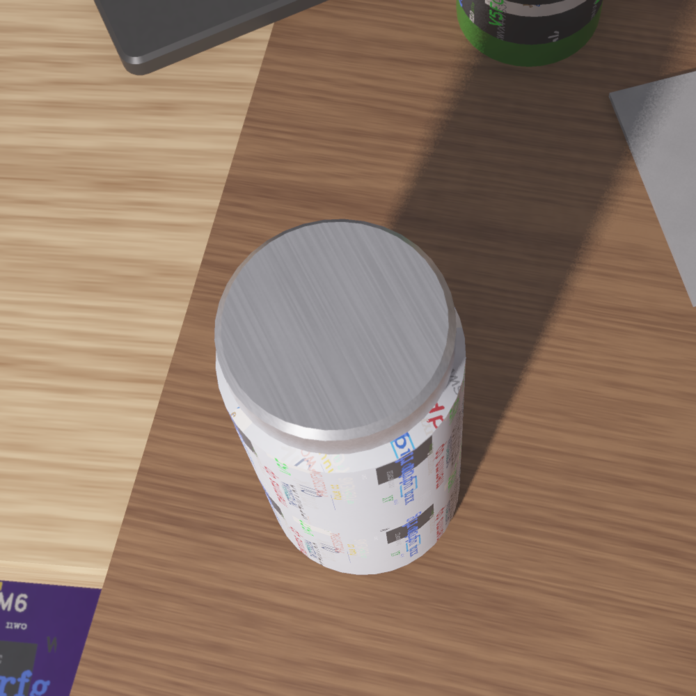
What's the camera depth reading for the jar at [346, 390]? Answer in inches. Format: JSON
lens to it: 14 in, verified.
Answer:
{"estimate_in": 14}
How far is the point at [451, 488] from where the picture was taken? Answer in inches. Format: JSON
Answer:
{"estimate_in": 18.1}
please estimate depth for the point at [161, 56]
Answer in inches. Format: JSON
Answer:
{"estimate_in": 23.6}
